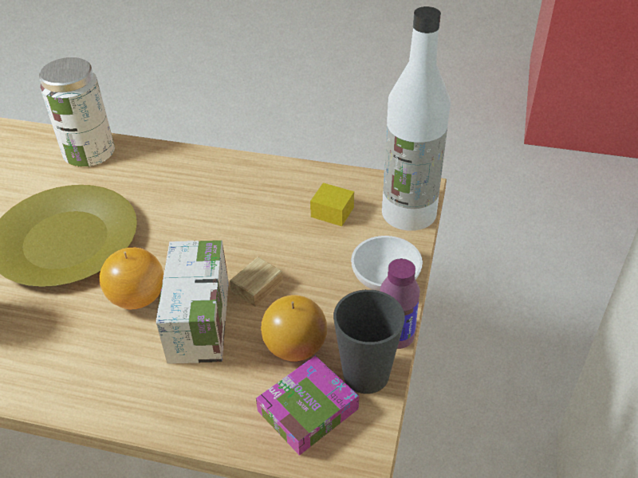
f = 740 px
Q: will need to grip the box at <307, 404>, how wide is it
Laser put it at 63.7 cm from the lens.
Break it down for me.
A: Distance: about 63.7 cm (as stated)
Endpoints: (274, 429), (339, 378)
Size in the image = sqrt((339 - 274)^2 + (429 - 378)^2) = 83 px
Actual size = distance * size in the image / focal length = 63.7 * 83 / 740 = 7.1 cm
